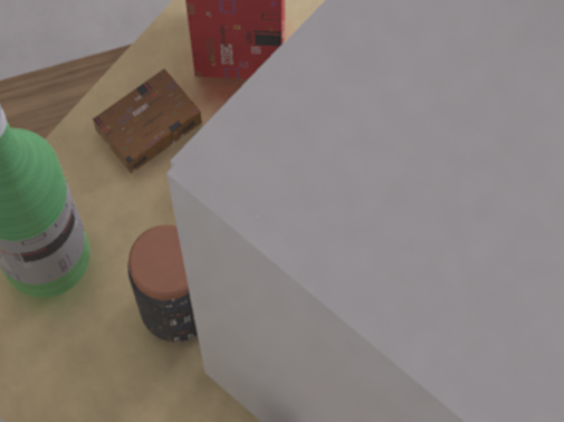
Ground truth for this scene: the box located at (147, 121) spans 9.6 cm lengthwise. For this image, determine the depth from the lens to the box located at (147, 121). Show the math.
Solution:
Real size = 9.6 cm (as stated)
Opposite edges: (109, 147), (185, 93)
Apparent size = √((185 - 109)² + (147 - 93)²) = 93 px
Focal length ≈ 1500 px
Distance = focal length × real size / apparent size = 1500 × 9.6 / 93 = 154.8 cm
